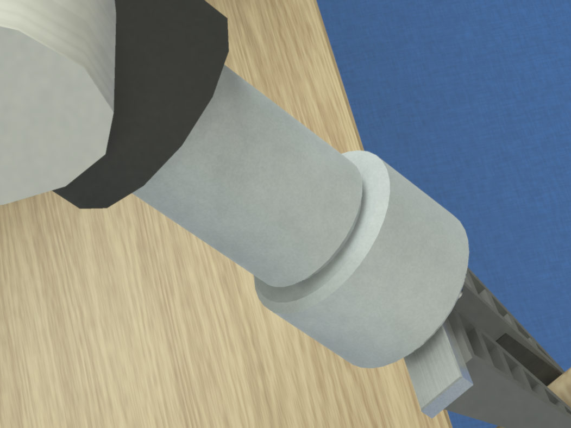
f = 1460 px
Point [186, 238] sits 0.68 metres from the camera.
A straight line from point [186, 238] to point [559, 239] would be 0.87 metres long.
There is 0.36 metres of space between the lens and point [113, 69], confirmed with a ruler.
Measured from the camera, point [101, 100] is 0.35 metres away.
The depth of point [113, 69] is 0.36 metres.
